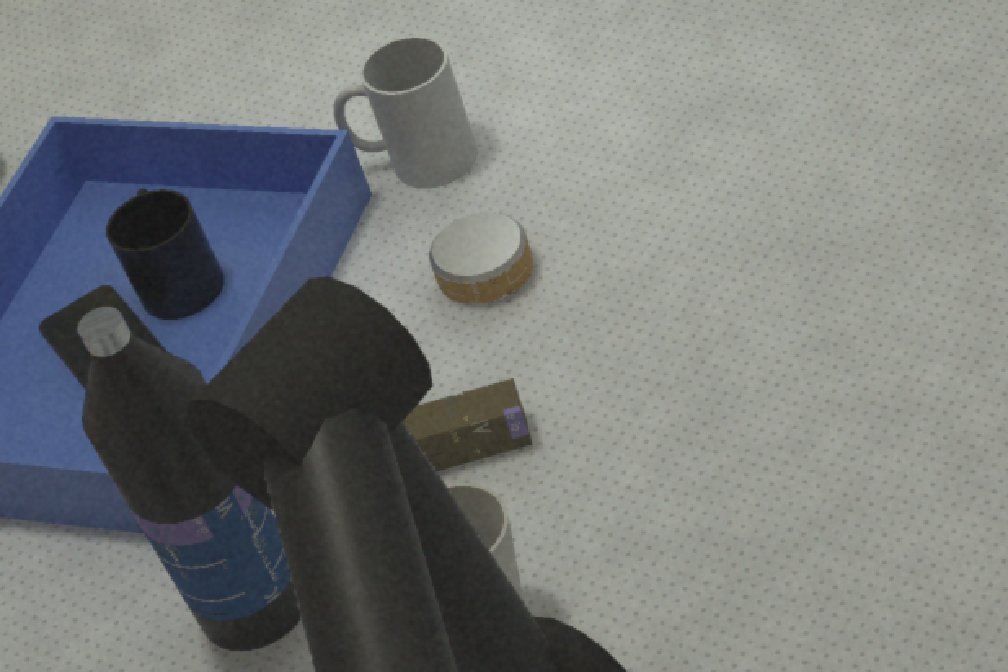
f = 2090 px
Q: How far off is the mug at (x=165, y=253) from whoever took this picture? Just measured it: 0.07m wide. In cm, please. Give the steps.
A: Real size ≈ 7.0 cm (given)
Edge pixels: (126, 272), (203, 233)
Size in pixels = sqrt((203 - 126)^2 + (272 - 233)^2) = 86 px
Distance from the camera = focal length * real size / size in pixels = 2090 * 7.0 / 86 = 170.1 cm
